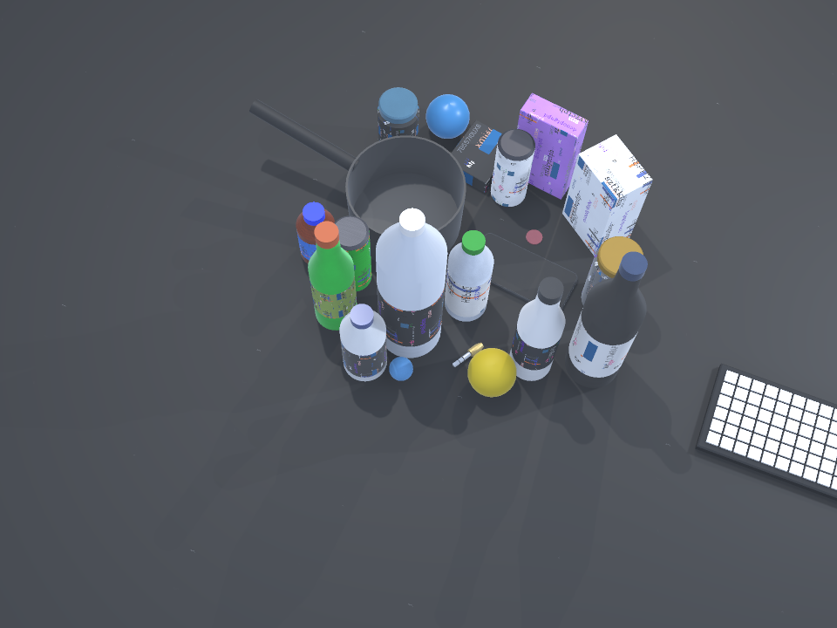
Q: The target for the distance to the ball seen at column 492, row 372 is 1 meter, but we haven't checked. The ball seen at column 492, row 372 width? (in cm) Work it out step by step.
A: Depth ≈ 143.6 cm
Opposite edges: (467, 372), (516, 372)
Size in the image = 516 - 467 = 49 px
Focal length ≈ 1070 px
Actual size = depth * size in the image / focal length = 143.6 * 49 / 1070 = 6.6 cm
